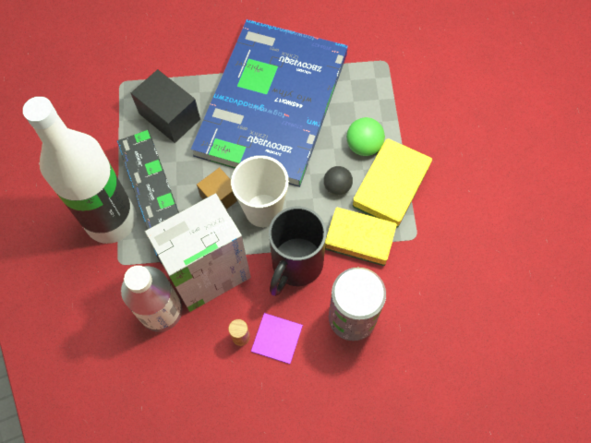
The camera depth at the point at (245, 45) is 109 cm.
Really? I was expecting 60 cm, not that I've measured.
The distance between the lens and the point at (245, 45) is 109 cm.
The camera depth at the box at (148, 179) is 99 cm.
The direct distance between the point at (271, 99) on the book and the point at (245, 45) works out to 11 cm.
